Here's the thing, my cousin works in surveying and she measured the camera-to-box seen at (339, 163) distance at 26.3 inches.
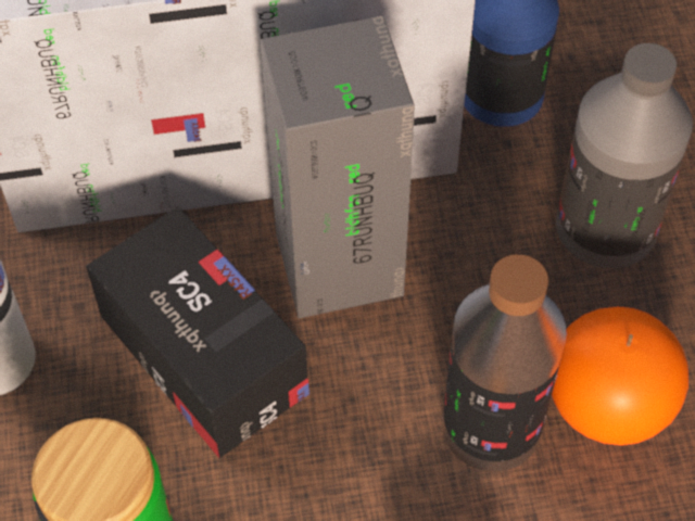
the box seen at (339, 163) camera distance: 26.3 inches
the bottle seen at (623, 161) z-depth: 28.1 inches
